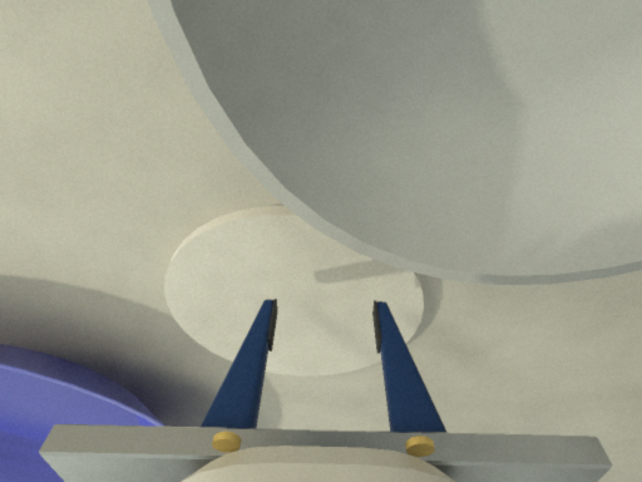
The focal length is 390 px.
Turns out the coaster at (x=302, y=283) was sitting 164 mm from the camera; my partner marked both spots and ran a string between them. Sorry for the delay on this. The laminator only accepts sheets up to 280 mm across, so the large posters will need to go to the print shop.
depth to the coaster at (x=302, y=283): 164 mm
